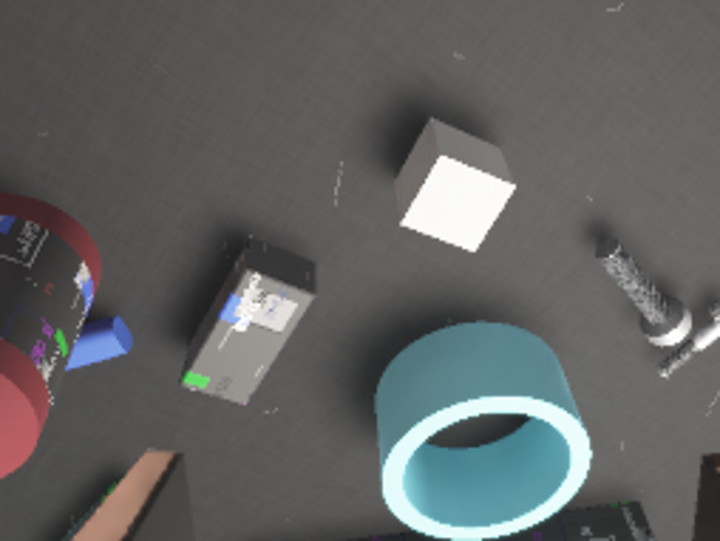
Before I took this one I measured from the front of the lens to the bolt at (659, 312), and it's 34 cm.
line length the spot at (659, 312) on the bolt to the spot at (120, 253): 23.3 cm
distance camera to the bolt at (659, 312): 34 cm
